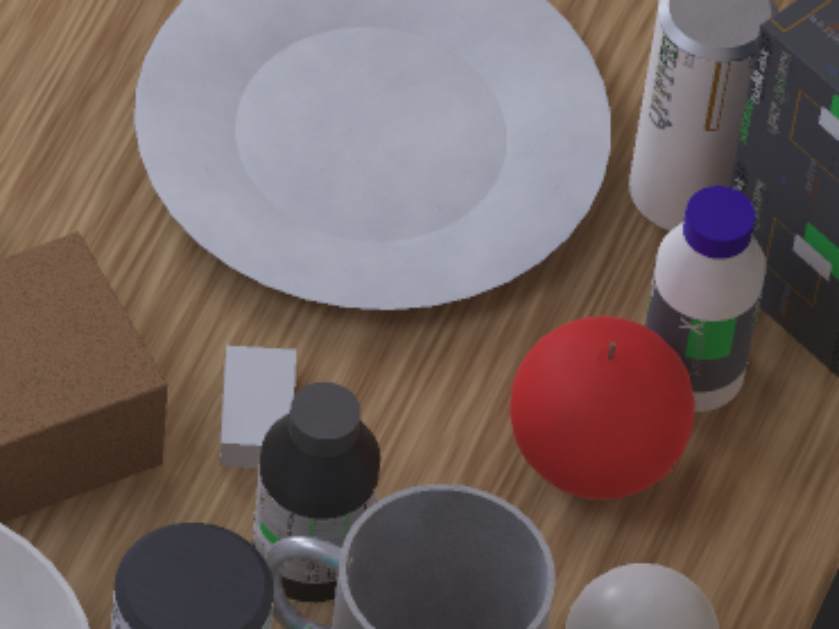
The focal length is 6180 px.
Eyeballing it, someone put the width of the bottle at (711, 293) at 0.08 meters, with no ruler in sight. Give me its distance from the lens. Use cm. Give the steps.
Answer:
Physical size ≈ 4.6 cm
Endpoints: (651, 286), (755, 307)
Size in the image = √((755 - 651)² + (307 - 286)²) = 106 px
Depth = focal length · physical size / size in the image = 6180 · 4.6 / 106 = 268.2 cm
